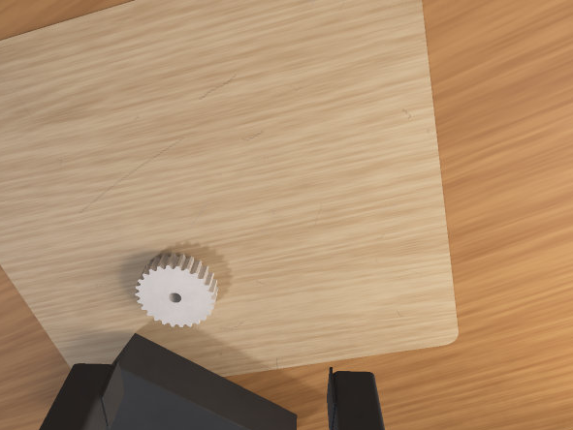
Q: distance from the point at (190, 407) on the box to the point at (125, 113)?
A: 19.3 centimetres
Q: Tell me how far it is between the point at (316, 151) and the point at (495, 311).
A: 15.8 centimetres
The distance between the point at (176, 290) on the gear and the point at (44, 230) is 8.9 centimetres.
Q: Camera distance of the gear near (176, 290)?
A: 29.4 centimetres
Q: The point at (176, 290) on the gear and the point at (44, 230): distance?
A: 8.9 centimetres
